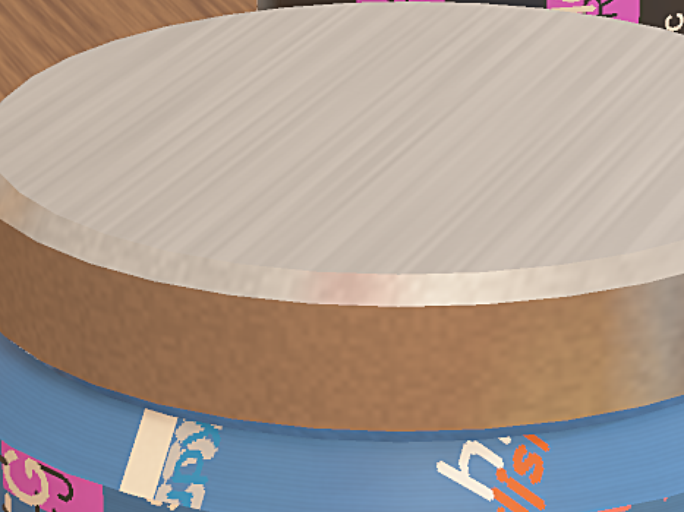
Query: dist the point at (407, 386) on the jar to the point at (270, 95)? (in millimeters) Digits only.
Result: 51
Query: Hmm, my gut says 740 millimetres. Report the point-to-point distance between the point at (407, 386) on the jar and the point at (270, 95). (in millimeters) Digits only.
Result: 51
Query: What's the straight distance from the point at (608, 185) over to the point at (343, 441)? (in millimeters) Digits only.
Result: 34
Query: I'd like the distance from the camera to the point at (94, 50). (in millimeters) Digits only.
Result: 332
